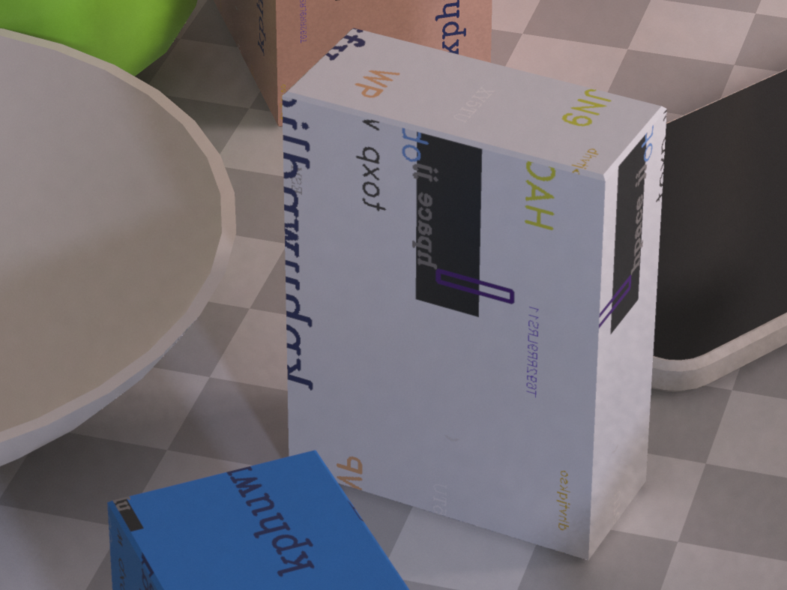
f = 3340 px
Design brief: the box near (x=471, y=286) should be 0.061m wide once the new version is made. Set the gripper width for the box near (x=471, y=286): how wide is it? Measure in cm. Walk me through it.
Depth ~ 65.8 cm
Endpoints: (285, 283), (655, 304)
Size in the image = sqrt((655 - 285)**2 + (304 - 283)**2) = 371 px
Real size = depth * size in the image / focal length = 65.8 * 371 / 3340 = 7.3 cm
